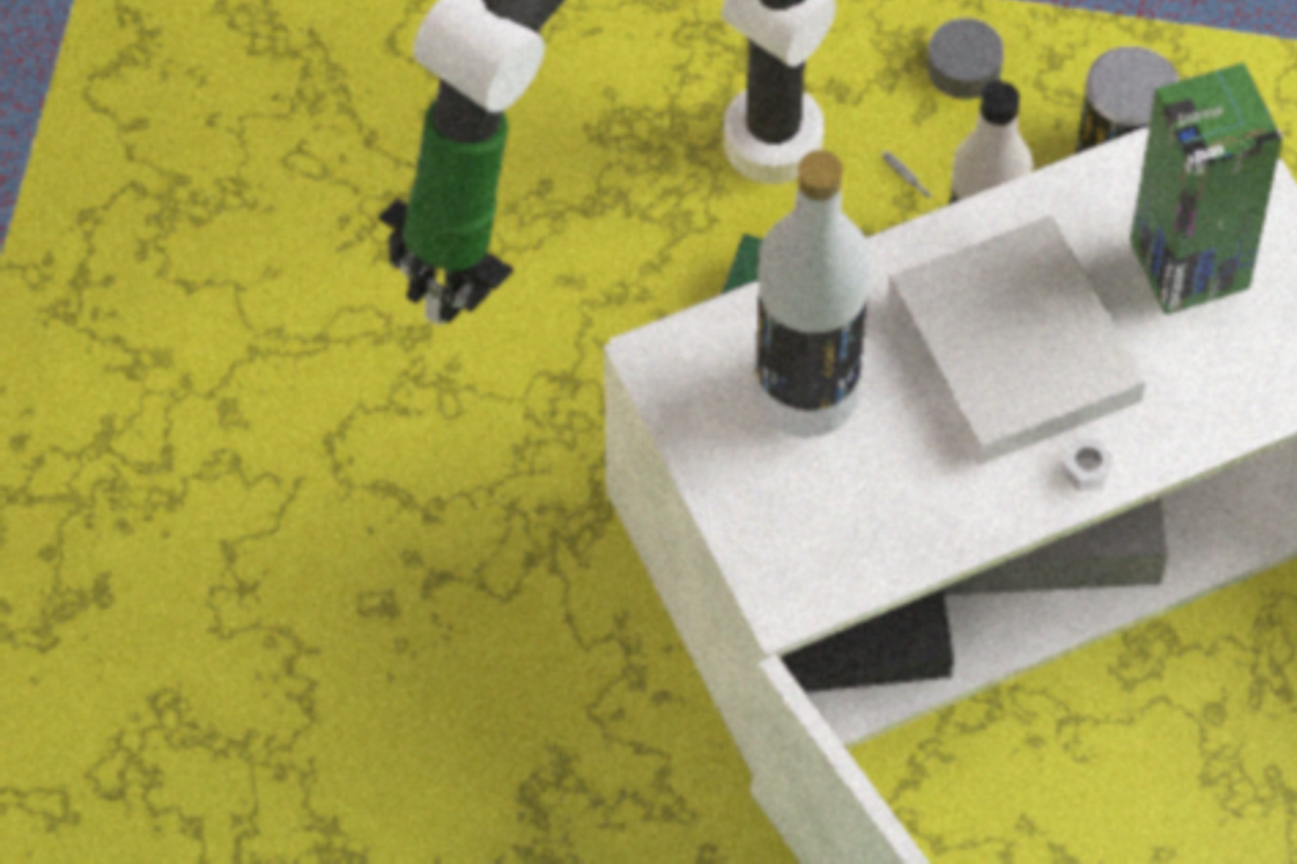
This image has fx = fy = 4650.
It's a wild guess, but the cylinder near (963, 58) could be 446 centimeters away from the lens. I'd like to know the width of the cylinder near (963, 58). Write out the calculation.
Distance from the camera ~ 372.2 cm
Edge pixels: (928, 57), (1002, 57)
Size in the image = 1002 - 928 = 74 px
Actual size = distance from the camera * size in the image / focal length = 372.2 * 74 / 4650 = 5.9 cm
